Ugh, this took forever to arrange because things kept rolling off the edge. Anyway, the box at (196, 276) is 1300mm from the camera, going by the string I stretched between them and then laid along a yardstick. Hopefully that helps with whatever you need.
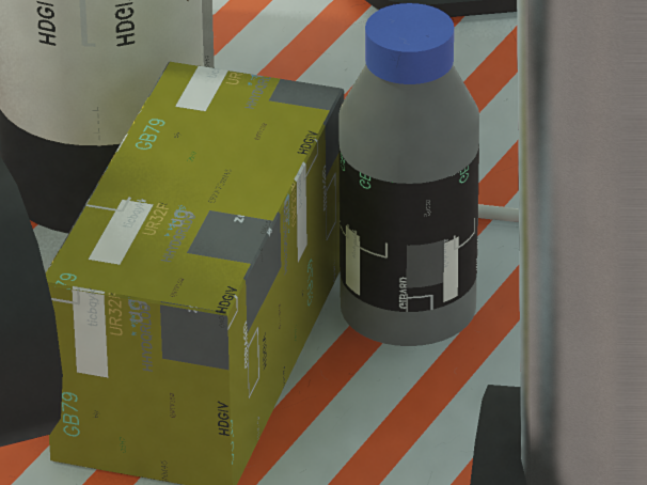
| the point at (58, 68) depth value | 1407mm |
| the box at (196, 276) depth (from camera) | 1300mm |
